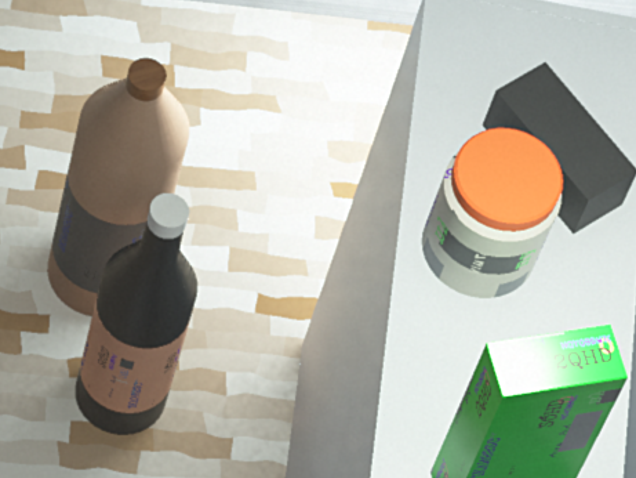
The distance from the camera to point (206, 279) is 3.16 metres.
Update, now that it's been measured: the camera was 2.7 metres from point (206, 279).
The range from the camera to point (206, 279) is 2.7 metres.
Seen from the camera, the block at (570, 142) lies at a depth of 2.2 metres.
